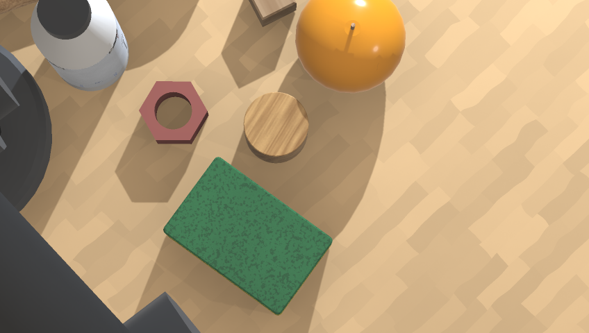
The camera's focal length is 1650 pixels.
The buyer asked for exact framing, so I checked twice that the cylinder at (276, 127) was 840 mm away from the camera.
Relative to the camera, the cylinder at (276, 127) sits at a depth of 840 mm.
